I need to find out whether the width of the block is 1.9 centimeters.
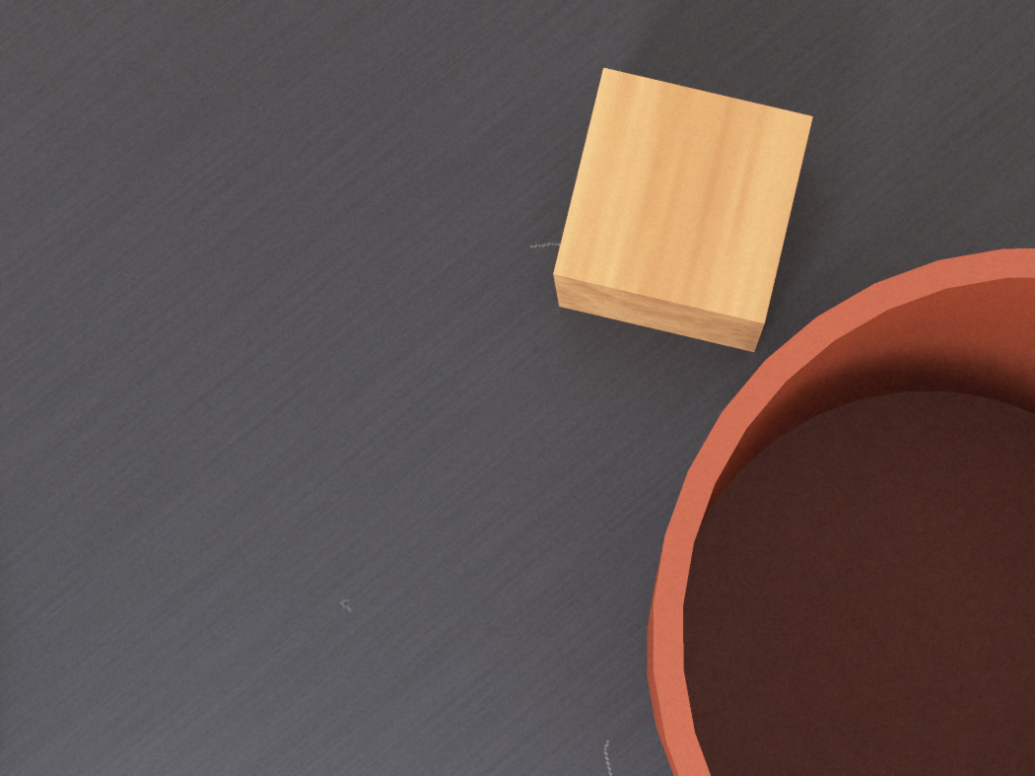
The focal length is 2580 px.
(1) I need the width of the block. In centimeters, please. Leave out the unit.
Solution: 2.9
